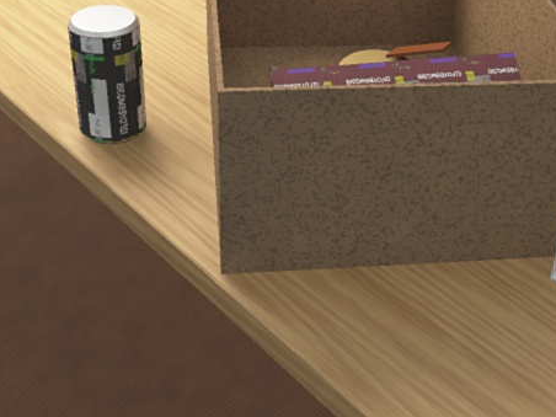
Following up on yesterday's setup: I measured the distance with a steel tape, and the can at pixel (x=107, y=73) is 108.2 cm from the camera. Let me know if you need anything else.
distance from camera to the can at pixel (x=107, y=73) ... 108.2 cm.
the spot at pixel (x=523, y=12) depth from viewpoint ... 107.8 cm.
